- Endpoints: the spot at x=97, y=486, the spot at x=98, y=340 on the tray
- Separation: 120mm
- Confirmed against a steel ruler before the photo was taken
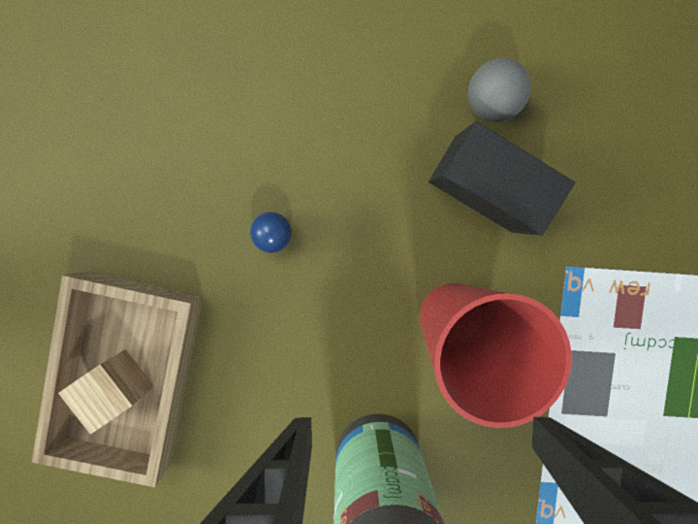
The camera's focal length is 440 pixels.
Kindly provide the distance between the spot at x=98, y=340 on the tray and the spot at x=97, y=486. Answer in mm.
The answer is 120mm.

